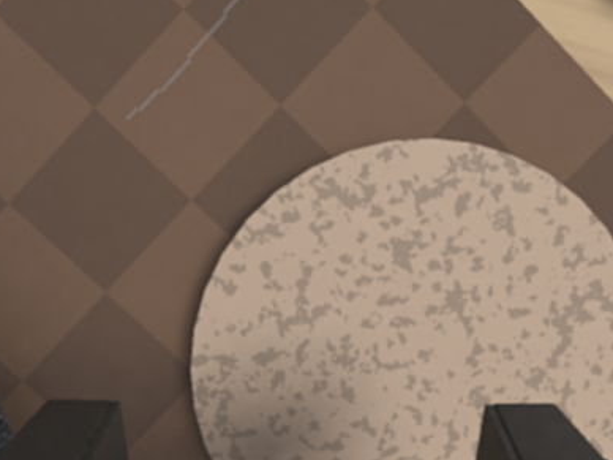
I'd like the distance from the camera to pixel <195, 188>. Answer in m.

0.13 m.

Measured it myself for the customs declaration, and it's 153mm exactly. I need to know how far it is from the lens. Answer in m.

0.153 m.

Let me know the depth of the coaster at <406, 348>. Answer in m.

0.15 m.

